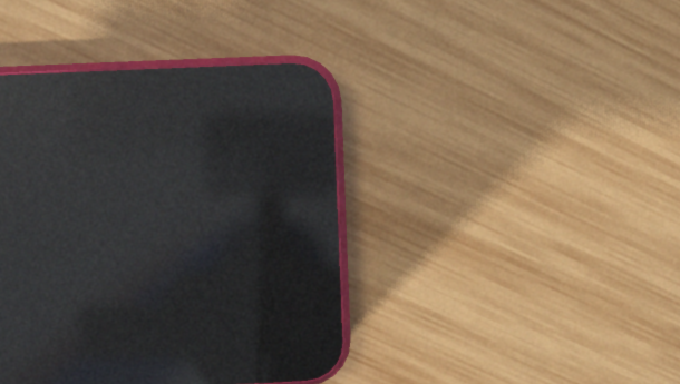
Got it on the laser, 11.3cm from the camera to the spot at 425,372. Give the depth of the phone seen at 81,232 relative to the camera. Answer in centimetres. 9.7cm
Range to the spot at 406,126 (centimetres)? 11cm
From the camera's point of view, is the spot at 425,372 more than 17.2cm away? No
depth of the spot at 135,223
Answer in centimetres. 9.8cm
